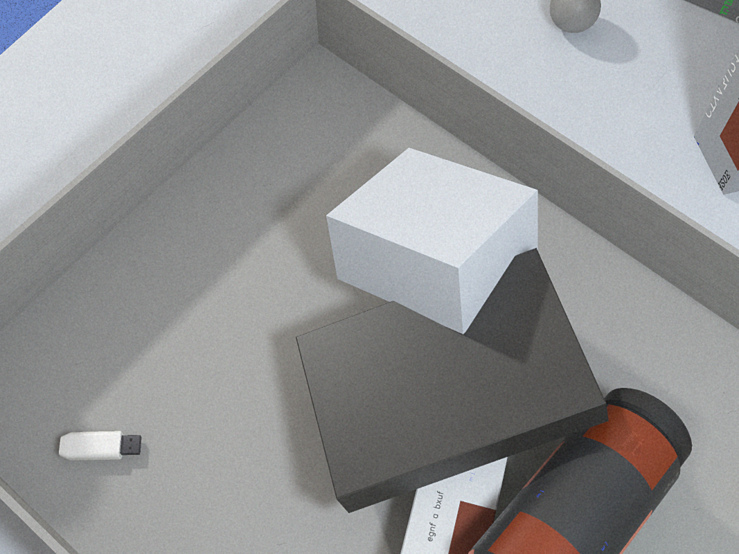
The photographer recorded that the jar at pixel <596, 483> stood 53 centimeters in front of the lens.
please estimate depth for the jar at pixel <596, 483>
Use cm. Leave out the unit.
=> 53
